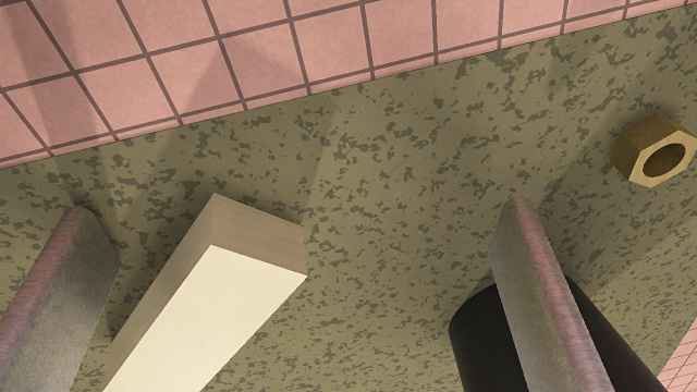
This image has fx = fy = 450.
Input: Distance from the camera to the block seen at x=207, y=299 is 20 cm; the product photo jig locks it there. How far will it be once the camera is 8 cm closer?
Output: 12 cm
